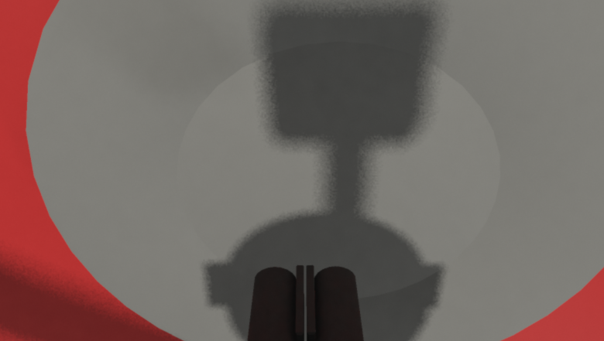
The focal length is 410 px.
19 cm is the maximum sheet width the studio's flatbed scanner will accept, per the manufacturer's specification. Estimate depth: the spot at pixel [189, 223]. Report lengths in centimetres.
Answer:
roughly 17.2 cm
